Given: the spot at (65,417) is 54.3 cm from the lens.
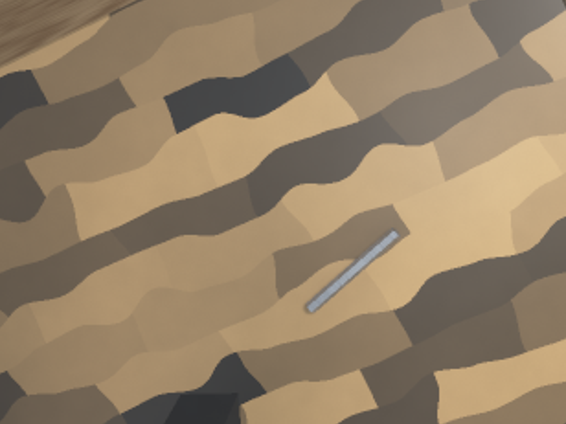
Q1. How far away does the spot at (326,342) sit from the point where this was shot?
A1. 48.8 cm

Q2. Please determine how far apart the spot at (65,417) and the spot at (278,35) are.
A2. 28.2 cm

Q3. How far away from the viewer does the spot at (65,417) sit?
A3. 54.3 cm

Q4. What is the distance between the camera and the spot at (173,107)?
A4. 48.7 cm

